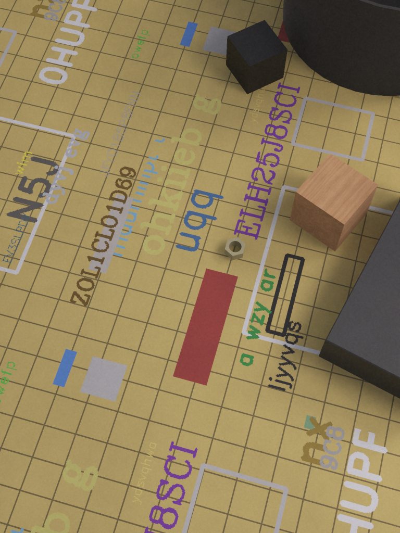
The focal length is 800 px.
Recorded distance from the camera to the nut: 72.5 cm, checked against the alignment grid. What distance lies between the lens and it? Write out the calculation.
Depth: about 72.5 cm (your figure)
Answer: 72.5 cm
